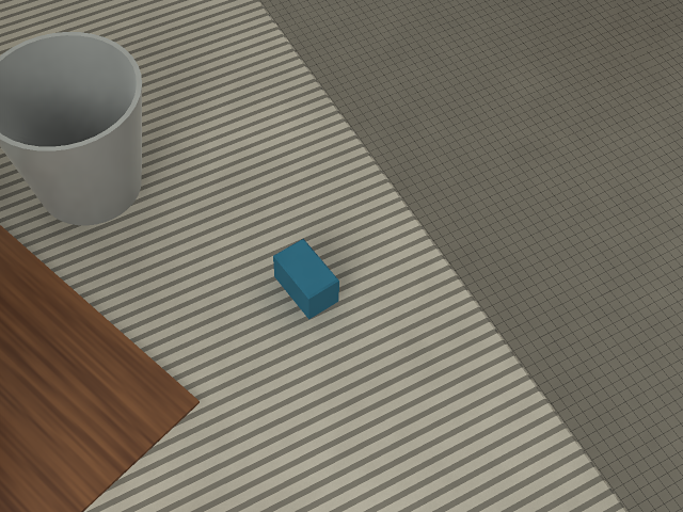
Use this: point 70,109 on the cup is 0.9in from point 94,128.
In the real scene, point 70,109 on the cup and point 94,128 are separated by 0.9in, point to point.
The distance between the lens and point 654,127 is 81in.
